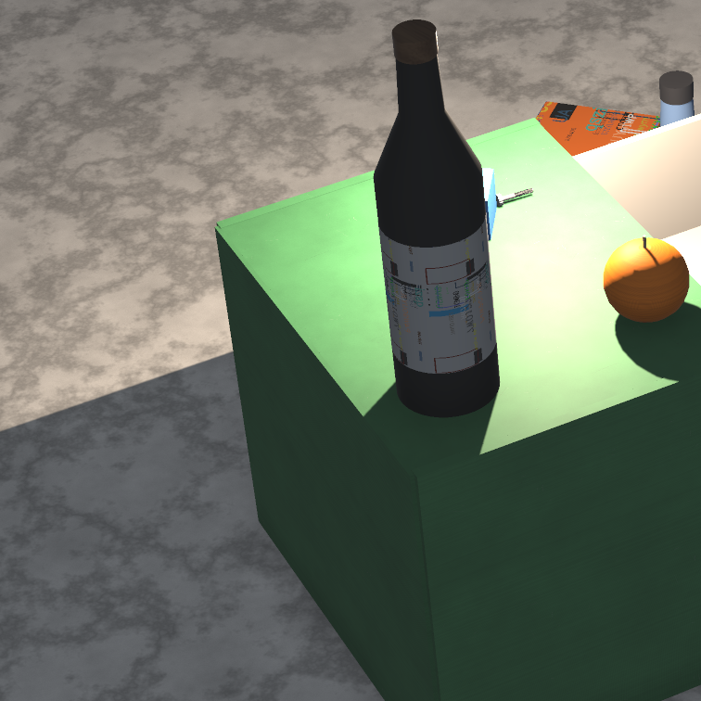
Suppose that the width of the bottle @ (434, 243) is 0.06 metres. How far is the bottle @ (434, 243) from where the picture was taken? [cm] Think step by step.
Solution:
Physical span ≈ 6.0 cm, as given
Edges: (378, 223), (485, 213)
Span in the image = √((485 − 378)² + (223 − 213)²) = 107 px
Focal length ≈ 3040 px
Distance from the camera = focal length × physical span ÷ span in the image = 3040 × 6.0 ÷ 107 = 170.5 cm
